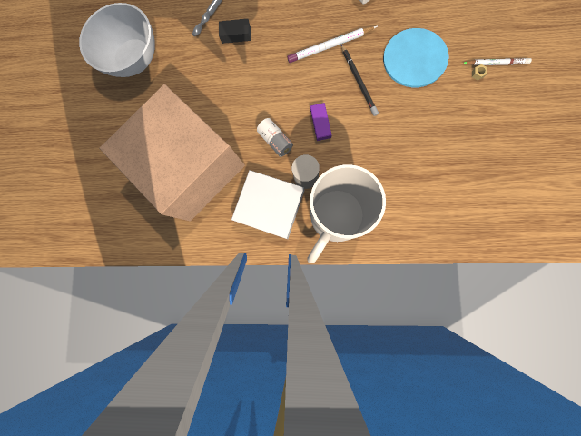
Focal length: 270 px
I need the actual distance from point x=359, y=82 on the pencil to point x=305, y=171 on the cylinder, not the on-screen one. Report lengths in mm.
Around 163 mm.
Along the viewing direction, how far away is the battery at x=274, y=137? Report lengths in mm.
I'd say 362 mm.
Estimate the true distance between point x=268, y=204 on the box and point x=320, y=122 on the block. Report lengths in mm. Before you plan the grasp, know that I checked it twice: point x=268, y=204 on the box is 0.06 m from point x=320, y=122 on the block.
I get 60 mm.
